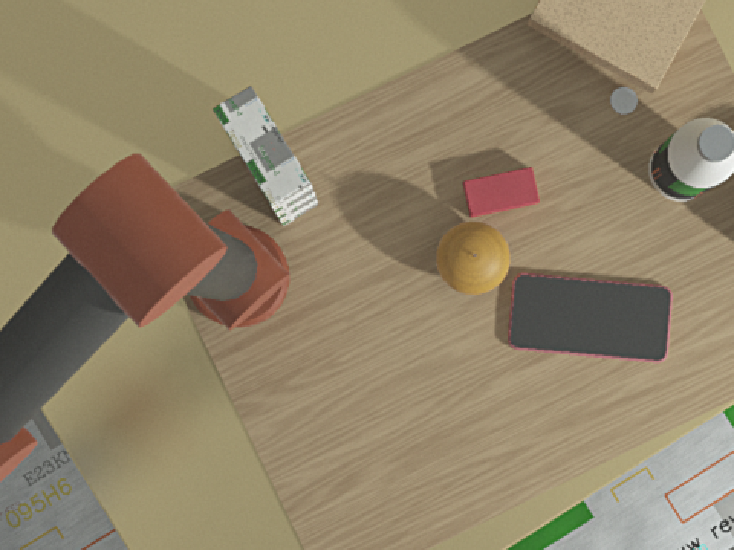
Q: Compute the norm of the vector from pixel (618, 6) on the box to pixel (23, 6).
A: 55.2 cm
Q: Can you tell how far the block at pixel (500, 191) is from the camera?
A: 159.8 cm
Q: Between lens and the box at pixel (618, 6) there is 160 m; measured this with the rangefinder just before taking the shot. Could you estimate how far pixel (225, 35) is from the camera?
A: 163 cm
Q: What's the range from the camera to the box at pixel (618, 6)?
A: About 159.5 cm, going by the photo. Is 160 m a typo?
